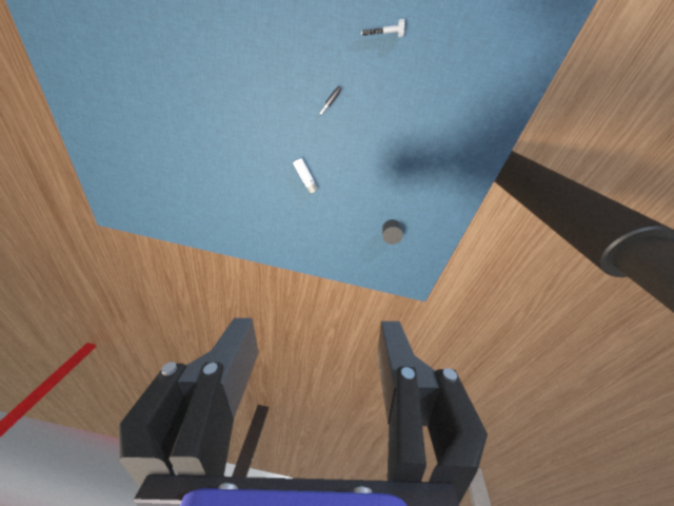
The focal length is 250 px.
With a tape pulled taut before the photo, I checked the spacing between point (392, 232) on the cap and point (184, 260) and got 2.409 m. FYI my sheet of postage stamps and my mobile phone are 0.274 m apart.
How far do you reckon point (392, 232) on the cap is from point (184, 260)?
2.409 m
